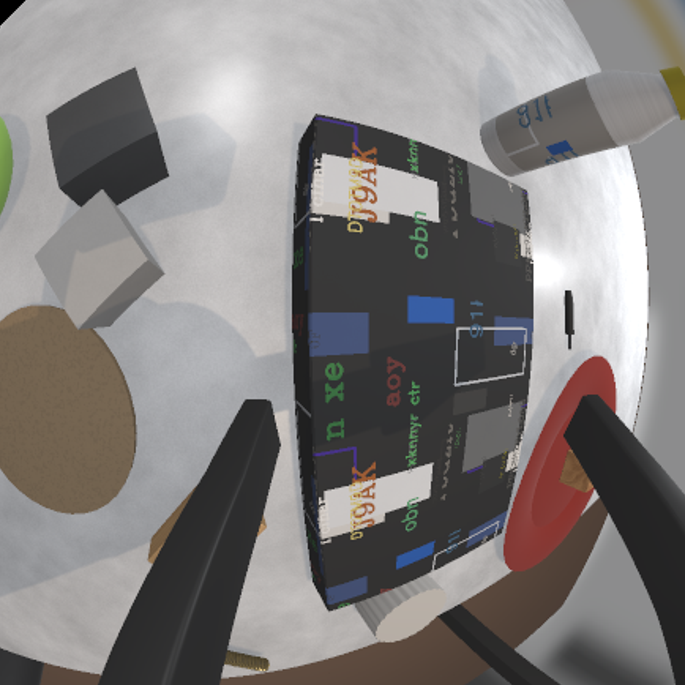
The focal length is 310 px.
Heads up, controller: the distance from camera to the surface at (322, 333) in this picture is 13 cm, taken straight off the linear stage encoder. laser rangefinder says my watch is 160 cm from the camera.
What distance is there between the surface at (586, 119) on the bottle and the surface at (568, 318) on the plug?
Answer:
20 cm
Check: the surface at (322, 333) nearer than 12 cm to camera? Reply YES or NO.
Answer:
NO
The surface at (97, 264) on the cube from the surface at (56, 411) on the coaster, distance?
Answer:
8 cm
